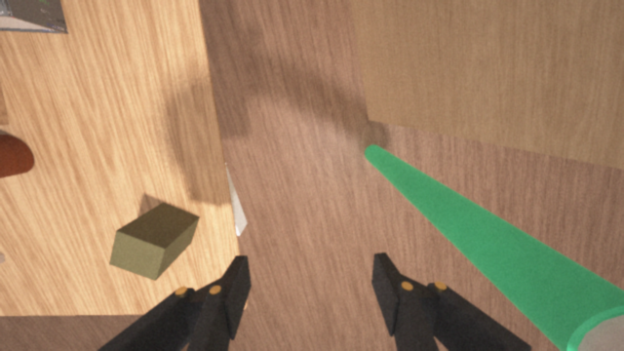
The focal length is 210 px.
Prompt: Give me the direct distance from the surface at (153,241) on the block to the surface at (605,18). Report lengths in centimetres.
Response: about 39.8 cm

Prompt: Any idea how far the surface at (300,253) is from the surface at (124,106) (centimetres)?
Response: about 127.7 cm

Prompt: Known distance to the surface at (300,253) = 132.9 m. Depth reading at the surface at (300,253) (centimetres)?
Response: Roughly 132.9 cm. The 132.9 m figure must have the wrong number or unit.

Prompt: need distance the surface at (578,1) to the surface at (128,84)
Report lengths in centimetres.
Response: about 39 cm

